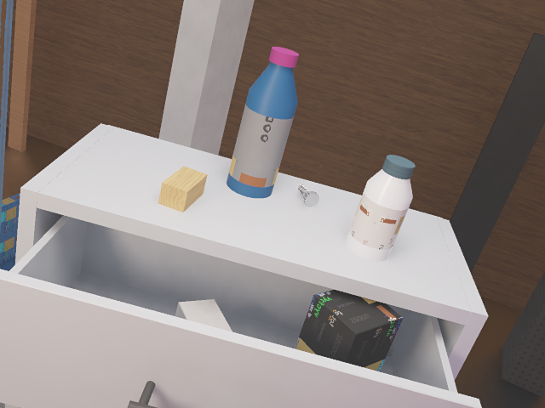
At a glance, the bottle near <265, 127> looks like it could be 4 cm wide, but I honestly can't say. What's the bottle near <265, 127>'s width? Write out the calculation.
Depth ≈ 63.3 cm
Edges: (243, 116), (290, 129)
Span in the image = √((290 − 243)² + (129 − 116)²) = 49 px
Focal length ≈ 570 px
True span = depth × span in the image ÷ focal length = 63.3 × 49 ÷ 570 = 5.4 cm
